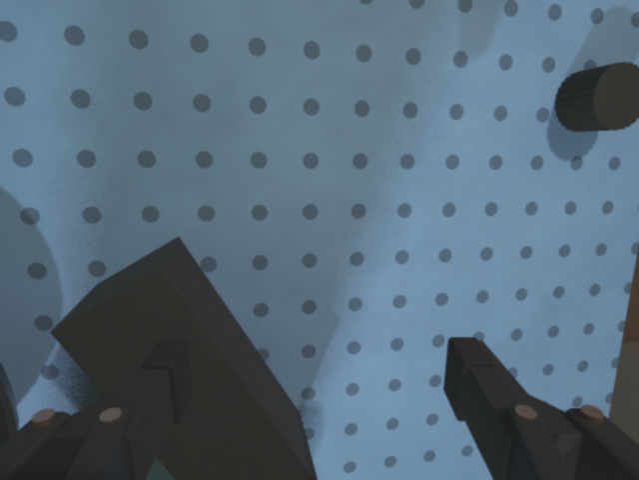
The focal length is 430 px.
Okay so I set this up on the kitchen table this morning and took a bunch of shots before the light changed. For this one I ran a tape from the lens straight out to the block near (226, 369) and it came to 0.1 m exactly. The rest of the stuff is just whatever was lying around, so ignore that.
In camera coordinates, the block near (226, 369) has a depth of 0.1 m.
